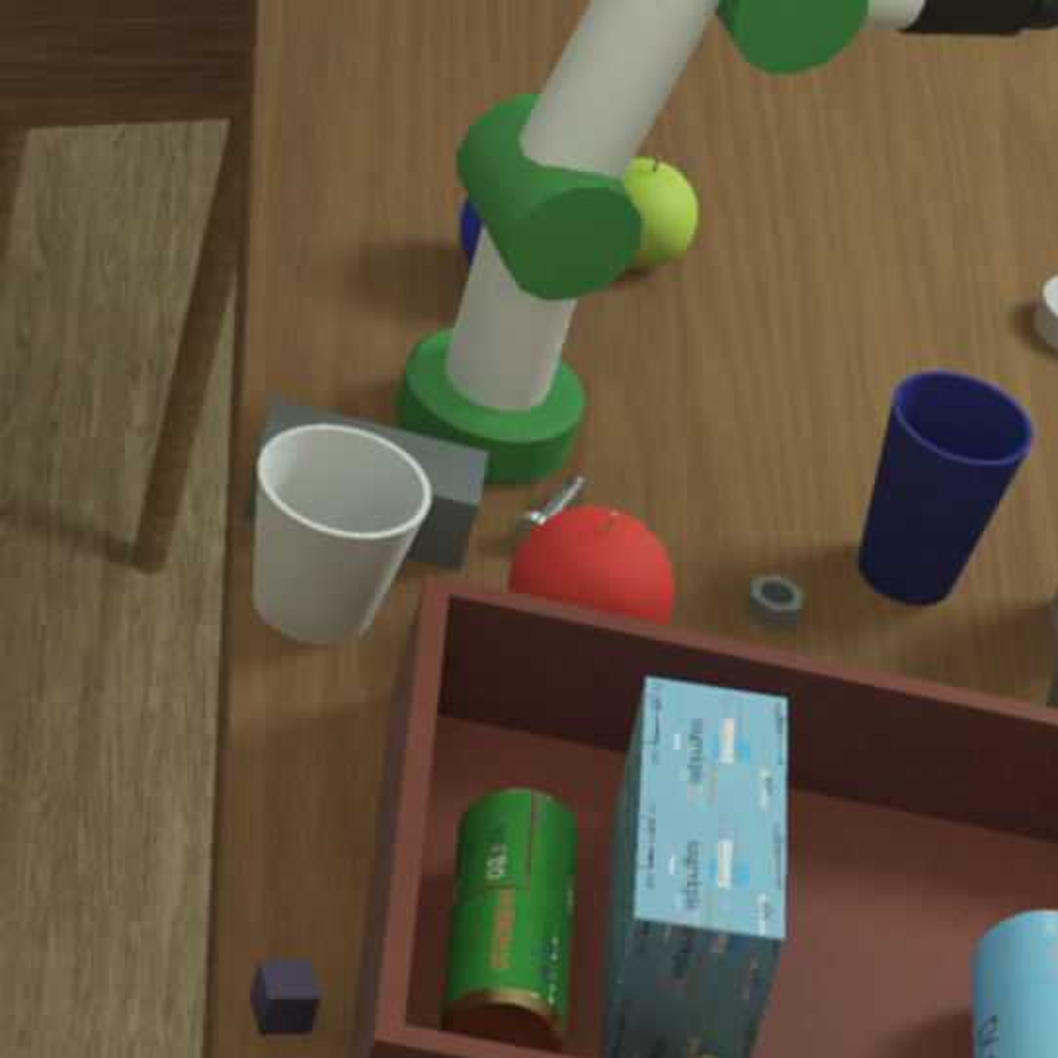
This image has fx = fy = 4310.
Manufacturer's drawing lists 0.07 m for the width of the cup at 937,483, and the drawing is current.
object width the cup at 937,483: 0.07 m
